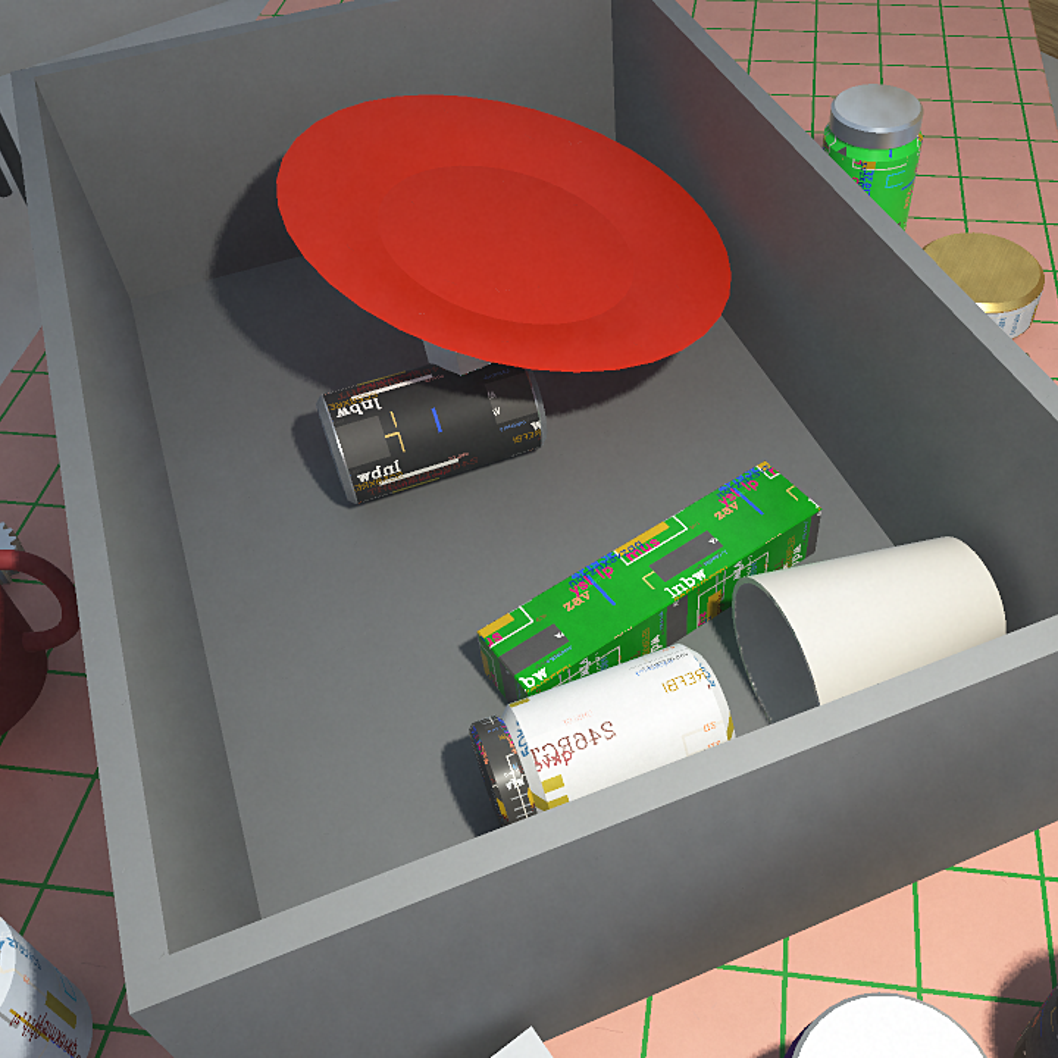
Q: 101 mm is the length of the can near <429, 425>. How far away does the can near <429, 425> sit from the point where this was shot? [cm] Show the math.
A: Actual size ≈ 10.1 cm, as given
Edges: (331, 451), (538, 388)
Apparent size = √((538 − 331)² + (451 − 388)²) = 216 px
Focal length ≈ 1150 px
Distance = focal length × actual size ÷ apparent size = 1150 × 10.1 ÷ 216 = 53.8 cm
